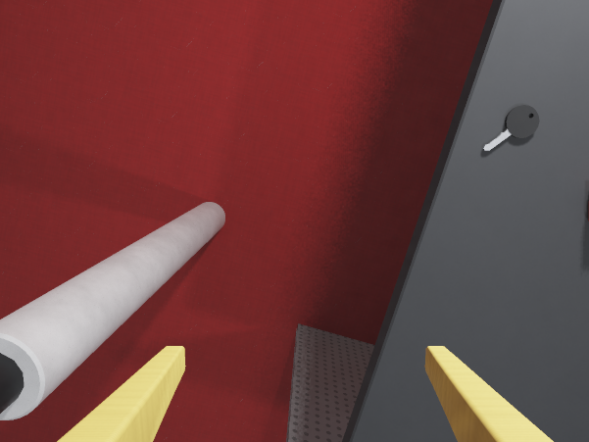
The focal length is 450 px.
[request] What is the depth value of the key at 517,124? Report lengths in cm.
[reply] roughly 37.8 cm
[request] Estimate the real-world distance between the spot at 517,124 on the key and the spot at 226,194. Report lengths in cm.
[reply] roughly 97.5 cm
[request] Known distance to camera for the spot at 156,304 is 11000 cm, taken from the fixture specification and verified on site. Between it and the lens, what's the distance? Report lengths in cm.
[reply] It looks closer to 134.5 cm, so I'd double-check that 11000 cm.
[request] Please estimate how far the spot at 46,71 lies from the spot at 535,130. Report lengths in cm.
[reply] roughly 127 cm
